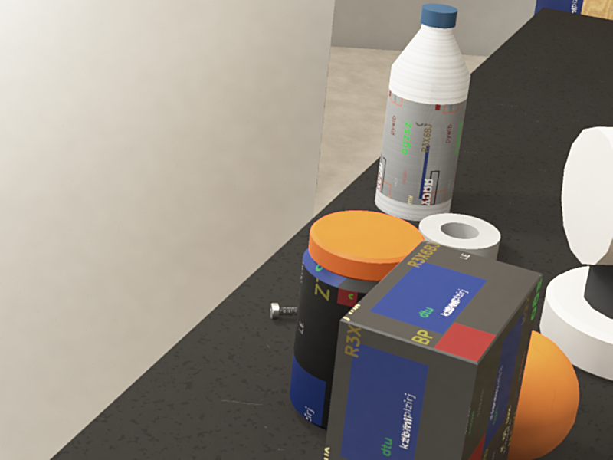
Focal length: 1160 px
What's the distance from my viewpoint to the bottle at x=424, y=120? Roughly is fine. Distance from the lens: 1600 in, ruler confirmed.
Roughly 38 in. The 1600 in figure must have the wrong number or unit.
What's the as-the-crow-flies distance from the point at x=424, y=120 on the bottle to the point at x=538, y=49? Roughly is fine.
25 in
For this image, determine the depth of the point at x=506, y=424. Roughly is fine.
22 in
